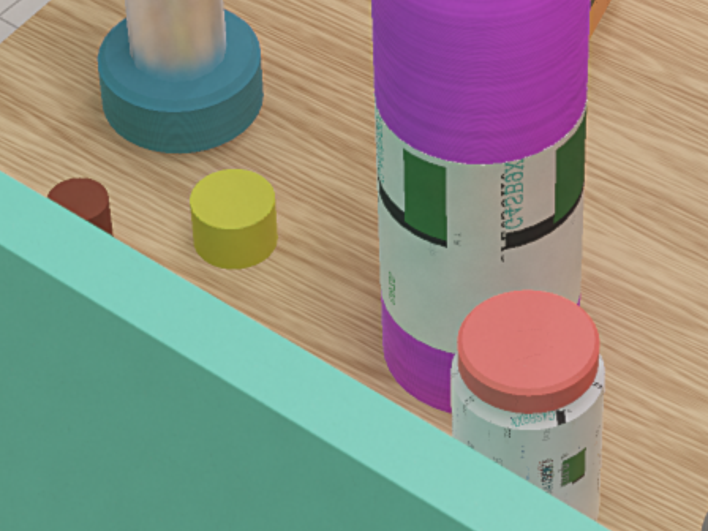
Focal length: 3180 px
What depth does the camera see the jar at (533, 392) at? 125.8 cm
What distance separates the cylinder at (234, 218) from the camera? 144.6 cm
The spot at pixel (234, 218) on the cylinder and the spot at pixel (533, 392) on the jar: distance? 23.7 cm
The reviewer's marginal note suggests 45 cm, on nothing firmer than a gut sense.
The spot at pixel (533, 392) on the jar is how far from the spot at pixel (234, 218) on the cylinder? 23.7 cm
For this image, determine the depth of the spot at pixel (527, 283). 133.9 cm
